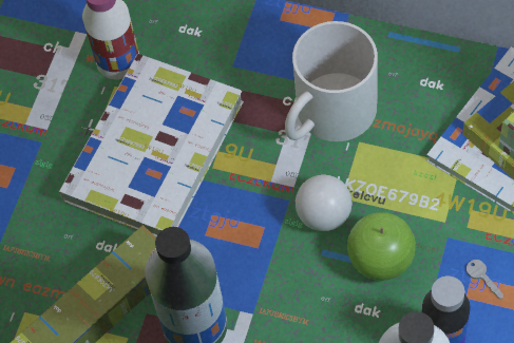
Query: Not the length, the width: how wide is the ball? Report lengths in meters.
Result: 0.05 meters
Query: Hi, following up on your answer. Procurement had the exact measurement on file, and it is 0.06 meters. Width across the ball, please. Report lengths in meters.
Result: 0.06 meters
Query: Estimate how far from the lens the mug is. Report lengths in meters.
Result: 1.72 meters
